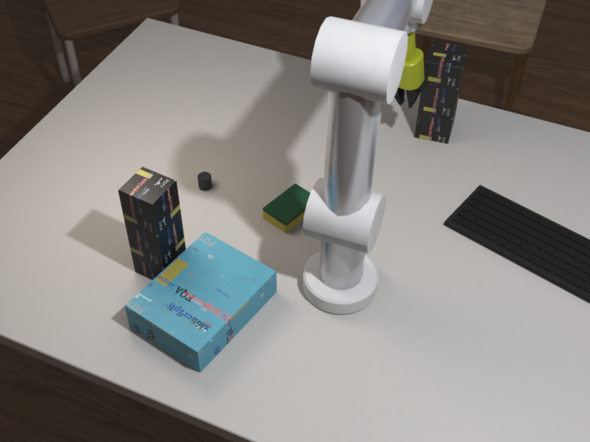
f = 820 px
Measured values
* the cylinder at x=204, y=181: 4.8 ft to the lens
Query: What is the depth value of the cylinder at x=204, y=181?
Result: Seen from the camera, the cylinder at x=204, y=181 lies at a depth of 4.8 ft.
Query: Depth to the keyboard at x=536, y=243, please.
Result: In camera coordinates, the keyboard at x=536, y=243 has a depth of 4.5 ft.
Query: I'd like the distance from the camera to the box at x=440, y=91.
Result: The range from the camera to the box at x=440, y=91 is 4.9 ft.
